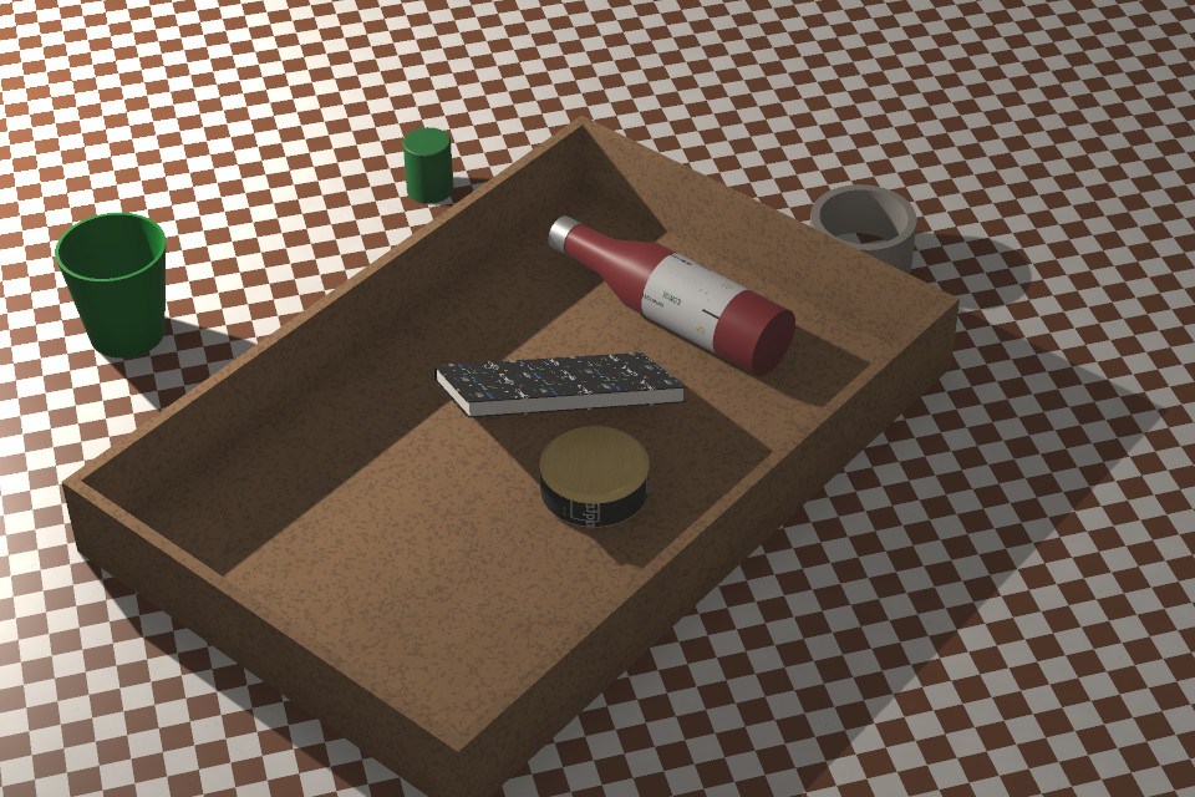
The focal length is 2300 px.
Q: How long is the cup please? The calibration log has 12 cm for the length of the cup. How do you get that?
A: Physical span ≈ 12.0 cm (given)
There's nothing to calculate: the length is 12.0 cm.
